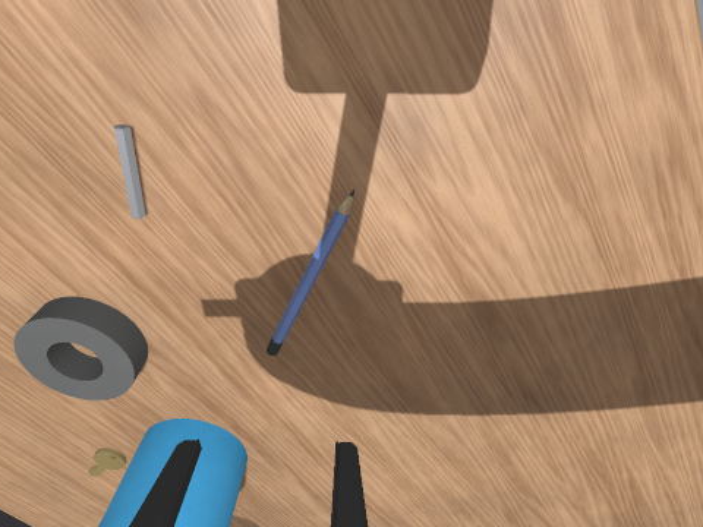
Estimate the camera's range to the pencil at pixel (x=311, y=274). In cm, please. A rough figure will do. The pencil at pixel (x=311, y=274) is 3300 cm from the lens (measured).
It looks closer to 23 cm, so I'd double-check that 3300 cm.

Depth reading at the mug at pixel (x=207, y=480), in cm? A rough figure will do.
roughly 28 cm

